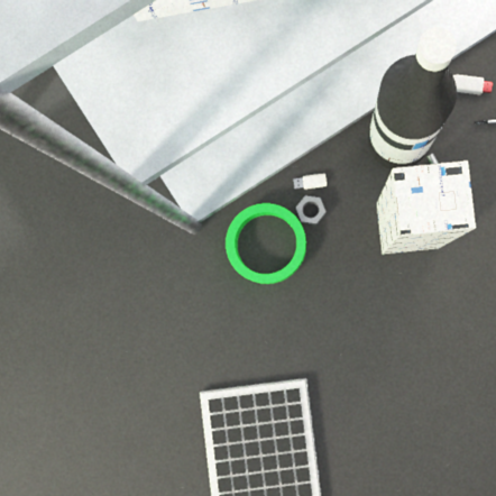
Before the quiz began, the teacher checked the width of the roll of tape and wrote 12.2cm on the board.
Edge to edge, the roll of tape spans 12.2cm.
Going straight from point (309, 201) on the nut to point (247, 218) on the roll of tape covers 10.2cm.
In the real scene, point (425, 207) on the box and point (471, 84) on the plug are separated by 37.2cm, point to point.
